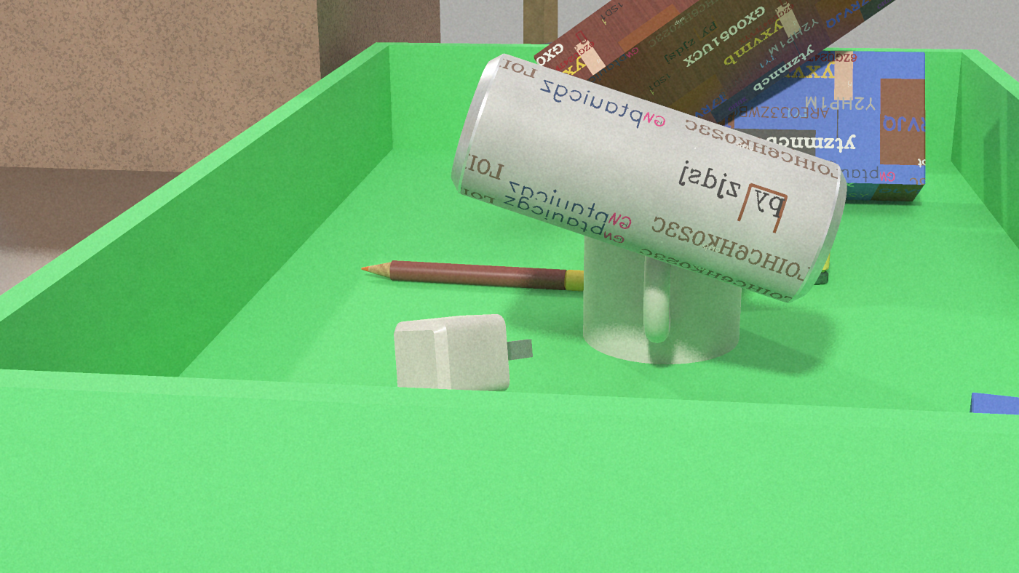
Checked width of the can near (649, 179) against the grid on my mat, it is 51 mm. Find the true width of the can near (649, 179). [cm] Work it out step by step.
Real size: about 5.1 cm, as given
So the width is 5.1 cm.
